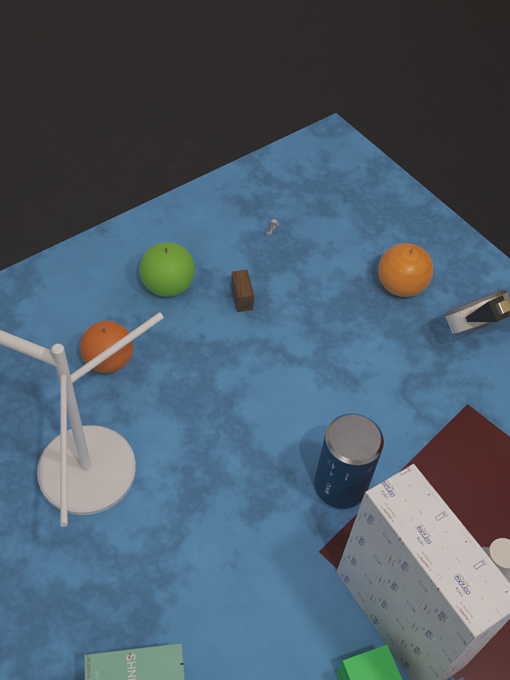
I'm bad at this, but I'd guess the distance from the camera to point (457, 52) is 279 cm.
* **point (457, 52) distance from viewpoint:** 277 cm.
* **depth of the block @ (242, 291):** 116 cm.
